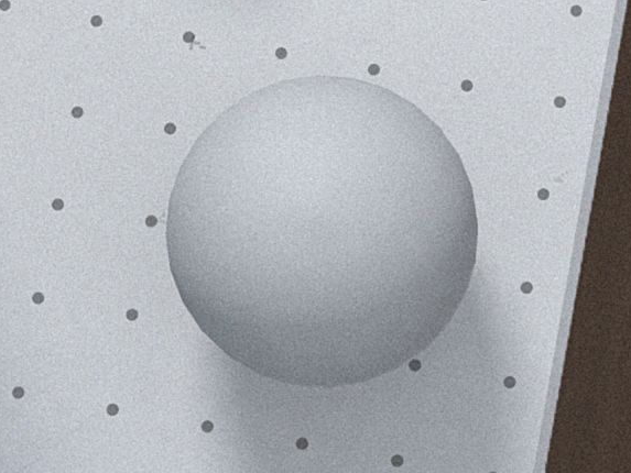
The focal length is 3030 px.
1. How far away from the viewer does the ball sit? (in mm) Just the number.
525
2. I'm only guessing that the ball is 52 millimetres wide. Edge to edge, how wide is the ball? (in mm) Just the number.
55
